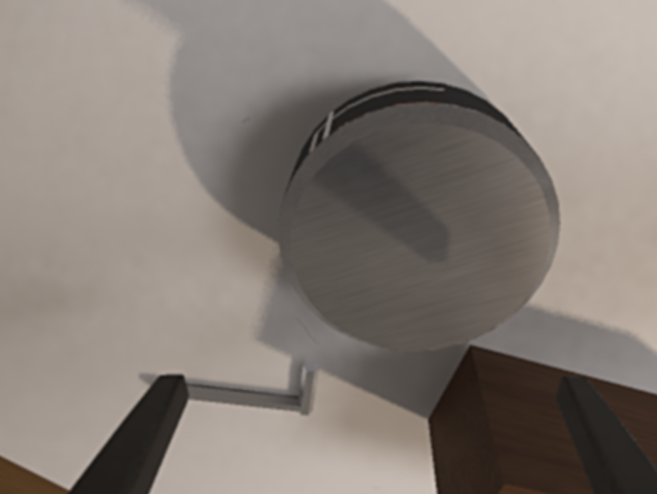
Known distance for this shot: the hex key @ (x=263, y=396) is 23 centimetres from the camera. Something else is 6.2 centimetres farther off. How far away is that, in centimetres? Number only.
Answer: 29.2
